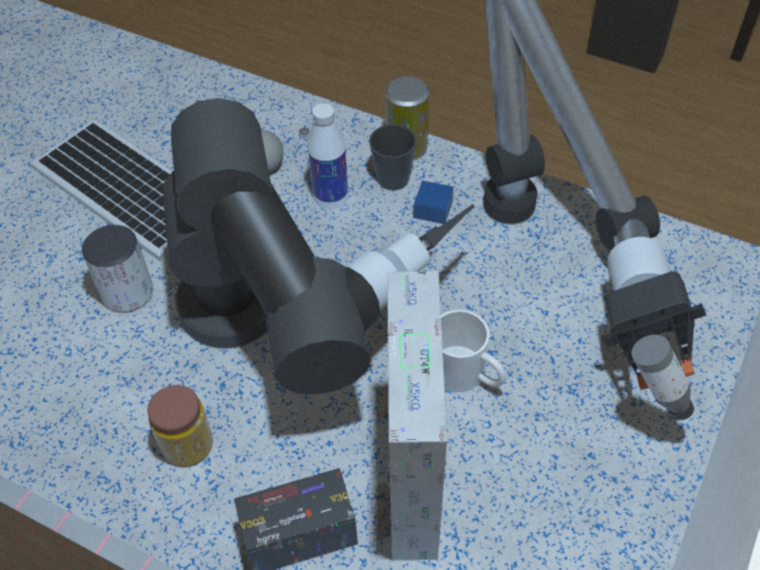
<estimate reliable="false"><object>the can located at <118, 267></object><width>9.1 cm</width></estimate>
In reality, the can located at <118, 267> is 7.1 cm wide.
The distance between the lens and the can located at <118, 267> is 124.7 cm.
